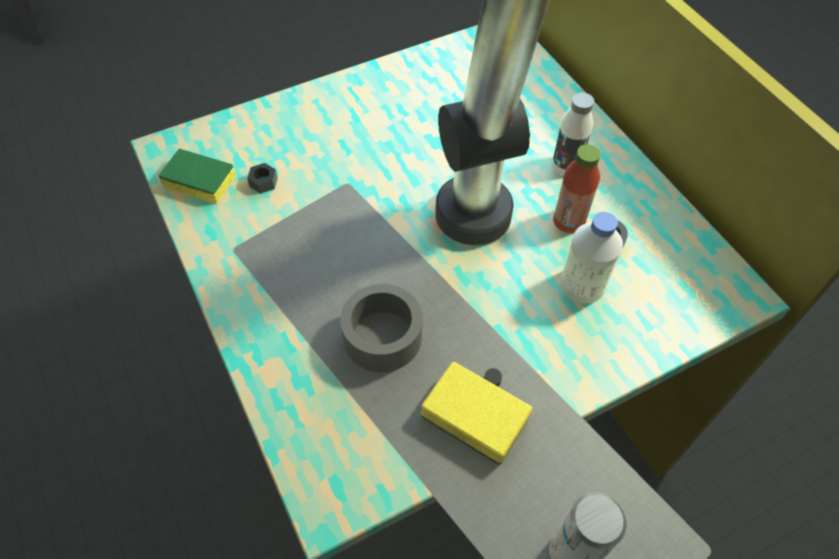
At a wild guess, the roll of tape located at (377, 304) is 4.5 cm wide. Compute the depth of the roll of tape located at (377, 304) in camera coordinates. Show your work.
Real size ~ 9.8 cm
Edge pixels: (342, 327), (421, 327)
Size in pixels = 421 - 342 = 79 px
Focal length ~ 730 px
Distance from the camera = focal length * real size / size in pixels = 730 * 9.8 / 79 = 90.6 cm
